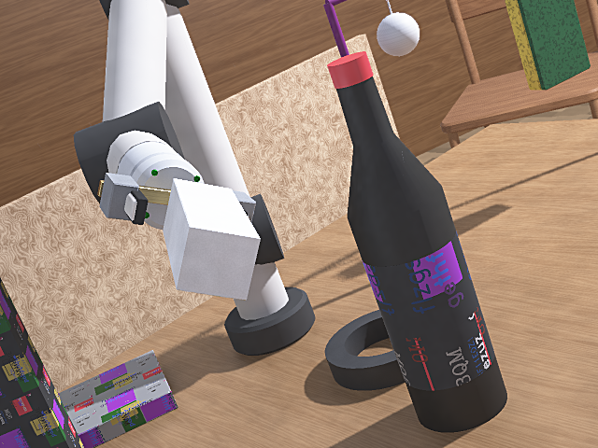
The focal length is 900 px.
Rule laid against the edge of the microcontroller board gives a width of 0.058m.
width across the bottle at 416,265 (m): 0.074
